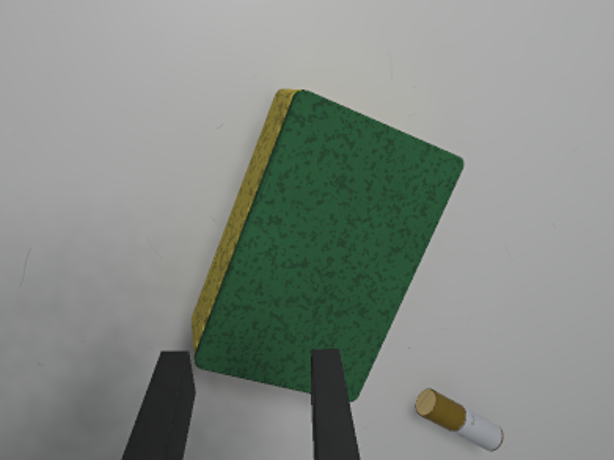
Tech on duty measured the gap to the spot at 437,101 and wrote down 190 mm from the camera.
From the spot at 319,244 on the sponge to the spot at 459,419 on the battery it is 118 mm.
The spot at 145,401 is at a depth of 90 mm.
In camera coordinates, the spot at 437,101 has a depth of 190 mm.
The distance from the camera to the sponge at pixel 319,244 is 158 mm.
